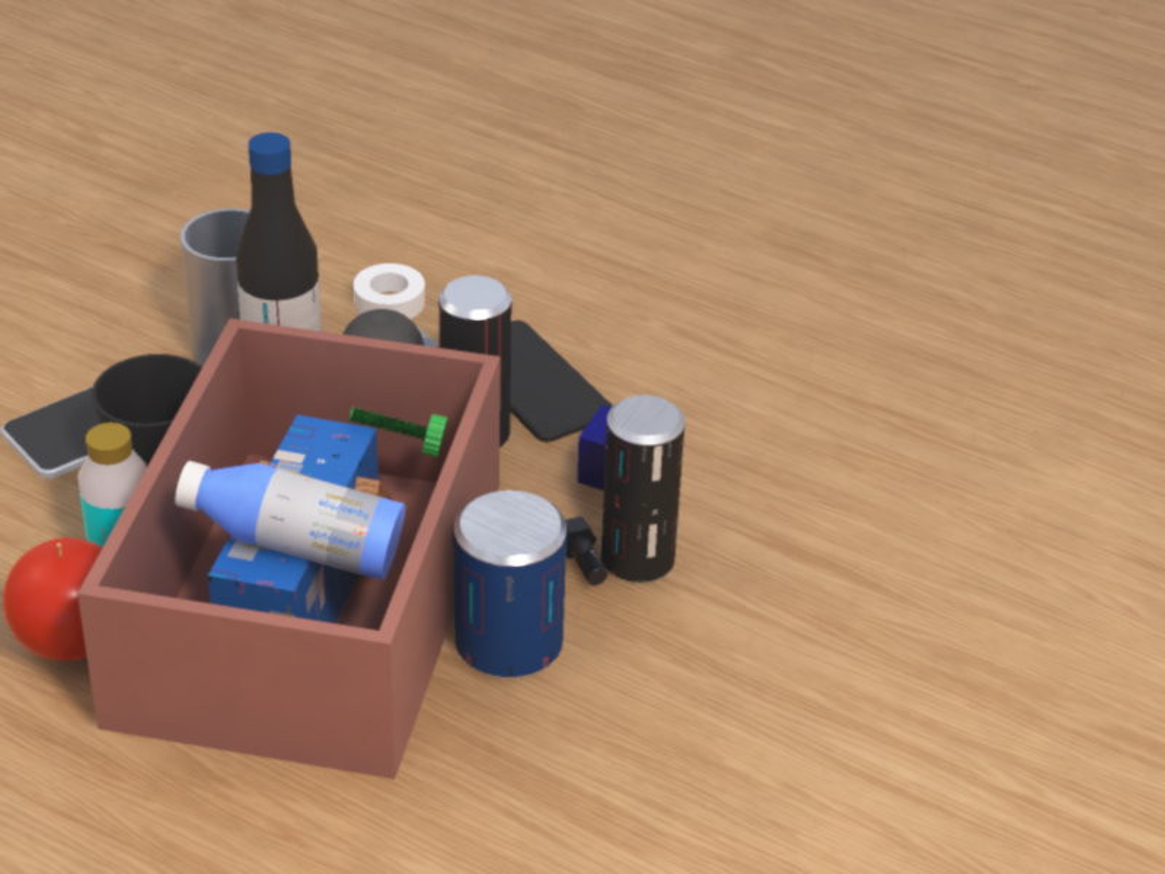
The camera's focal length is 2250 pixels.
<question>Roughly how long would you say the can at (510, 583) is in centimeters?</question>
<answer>I make the can at (510, 583) about 13 centimetres.</answer>
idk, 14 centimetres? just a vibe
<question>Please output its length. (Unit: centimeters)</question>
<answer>Around 13 centimetres, longest side.</answer>
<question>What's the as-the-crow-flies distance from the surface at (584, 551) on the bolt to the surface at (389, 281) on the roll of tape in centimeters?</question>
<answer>It's about 38 centimetres.</answer>
